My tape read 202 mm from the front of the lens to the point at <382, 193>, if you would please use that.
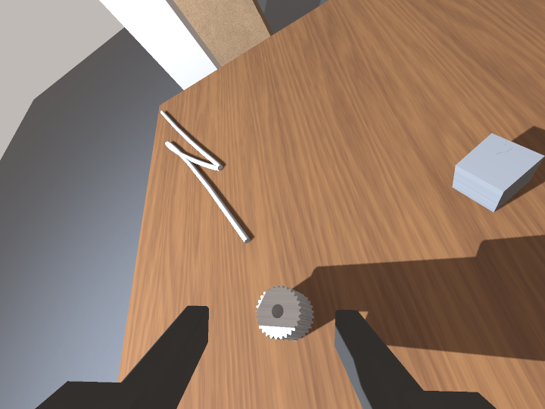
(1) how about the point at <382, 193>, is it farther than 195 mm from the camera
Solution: Yes
